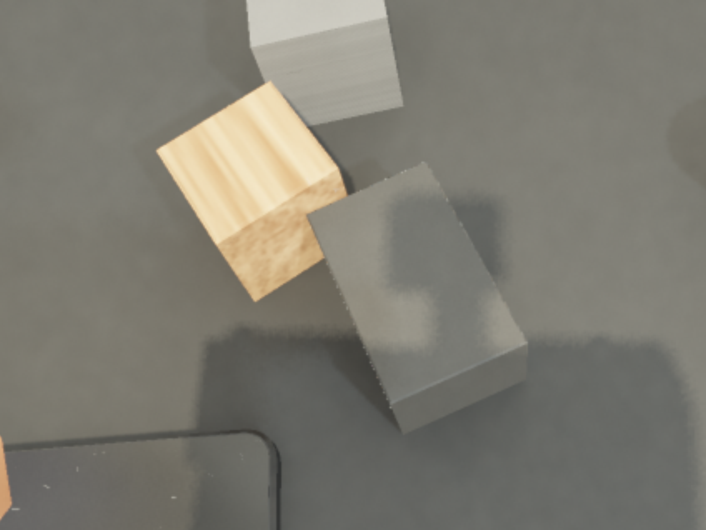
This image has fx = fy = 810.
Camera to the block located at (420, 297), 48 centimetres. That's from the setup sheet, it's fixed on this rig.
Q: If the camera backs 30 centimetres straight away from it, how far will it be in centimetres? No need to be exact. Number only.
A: 78
